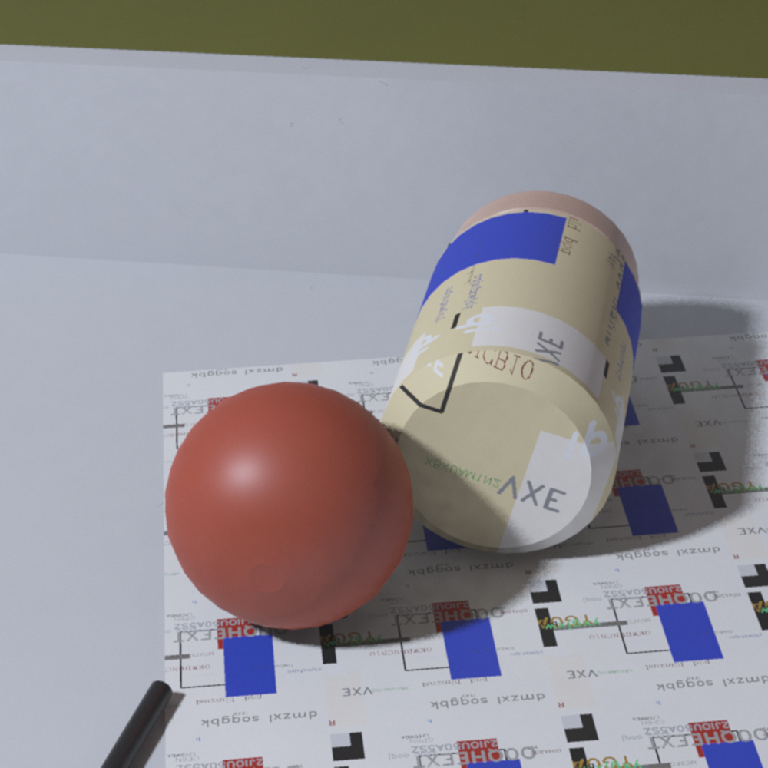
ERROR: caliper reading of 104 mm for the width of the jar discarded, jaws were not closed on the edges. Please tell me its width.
62 mm
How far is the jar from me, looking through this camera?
573 mm
